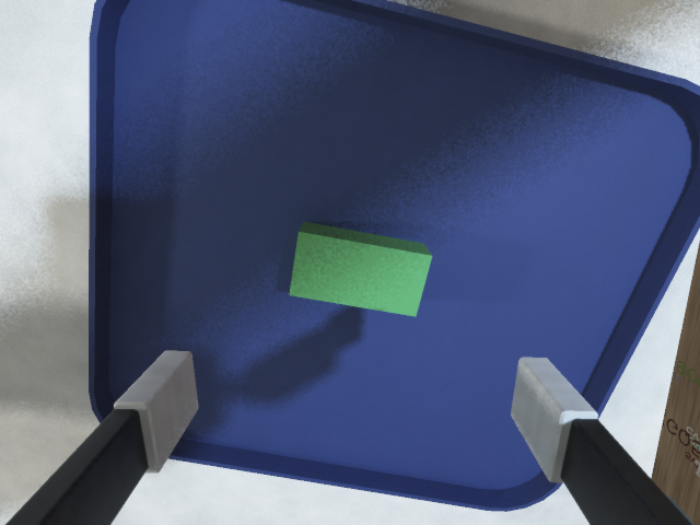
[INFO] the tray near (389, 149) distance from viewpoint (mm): 185
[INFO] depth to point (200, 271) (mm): 205
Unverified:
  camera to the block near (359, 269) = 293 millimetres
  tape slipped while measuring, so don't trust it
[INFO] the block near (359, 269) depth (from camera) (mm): 182
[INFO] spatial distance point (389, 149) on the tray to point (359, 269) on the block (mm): 61
